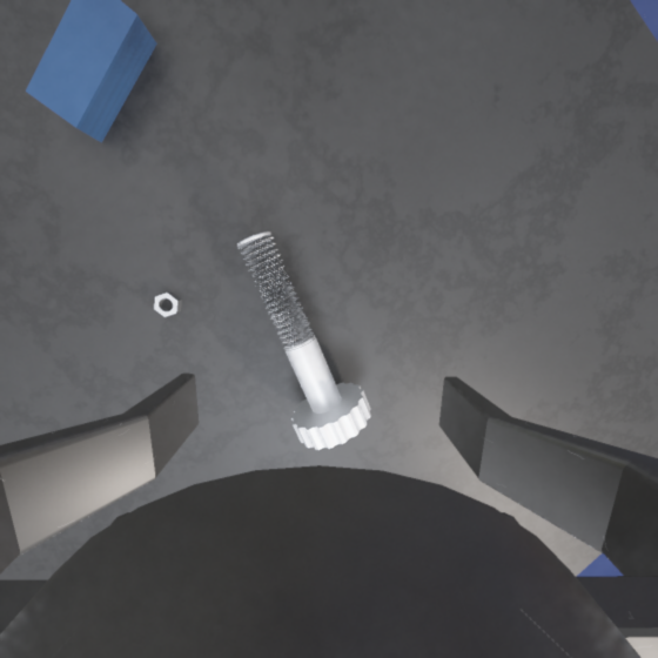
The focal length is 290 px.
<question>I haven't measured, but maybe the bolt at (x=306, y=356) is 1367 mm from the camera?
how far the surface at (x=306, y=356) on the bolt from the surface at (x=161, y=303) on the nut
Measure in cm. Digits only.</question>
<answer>9.7</answer>
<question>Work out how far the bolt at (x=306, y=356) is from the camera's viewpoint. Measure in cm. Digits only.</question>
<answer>16.2</answer>
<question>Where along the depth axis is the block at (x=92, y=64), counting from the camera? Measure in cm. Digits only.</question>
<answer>13.7</answer>
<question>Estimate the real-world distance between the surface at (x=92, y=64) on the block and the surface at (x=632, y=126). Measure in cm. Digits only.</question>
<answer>30.5</answer>
